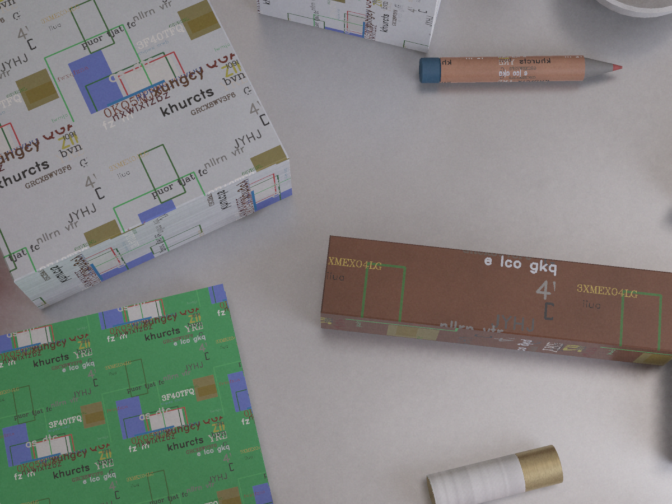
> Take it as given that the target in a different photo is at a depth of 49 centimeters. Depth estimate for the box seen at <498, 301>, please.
roughly 65.8 centimeters
